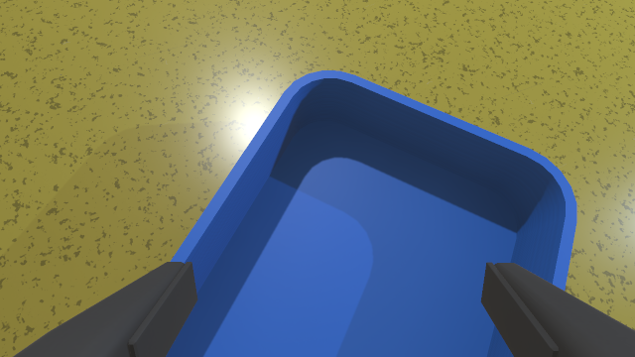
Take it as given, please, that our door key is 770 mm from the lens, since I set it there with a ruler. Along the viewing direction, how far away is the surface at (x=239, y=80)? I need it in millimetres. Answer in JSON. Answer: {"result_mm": 211}
